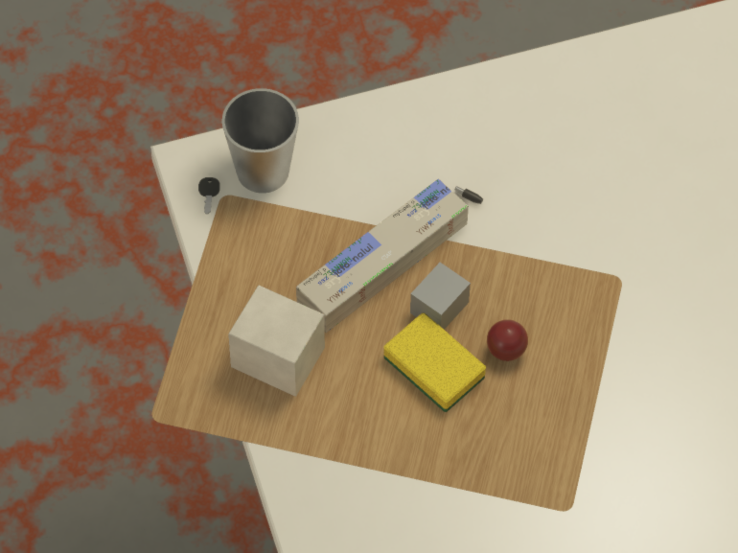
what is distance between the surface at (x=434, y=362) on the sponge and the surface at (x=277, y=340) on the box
17 cm
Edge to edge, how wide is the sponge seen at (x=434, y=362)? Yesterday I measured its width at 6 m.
That 6 m doesn't fit this picture. I'd estimate 6 cm.
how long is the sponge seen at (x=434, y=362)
9 cm
